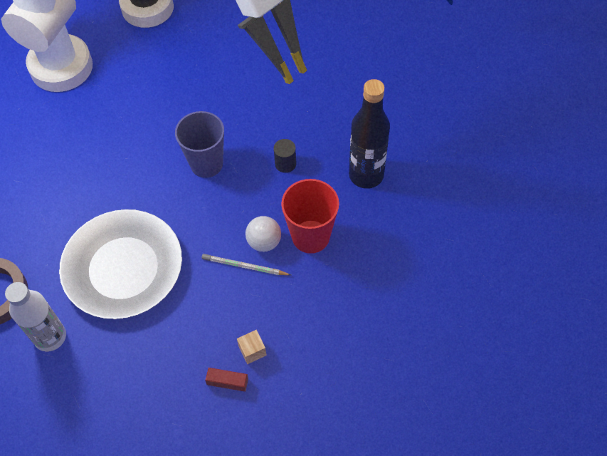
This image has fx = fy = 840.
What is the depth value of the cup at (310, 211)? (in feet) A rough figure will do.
4 ft

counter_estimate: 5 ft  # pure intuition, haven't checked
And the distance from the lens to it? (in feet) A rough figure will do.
4 ft

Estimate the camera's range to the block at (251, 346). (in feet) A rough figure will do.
4 ft

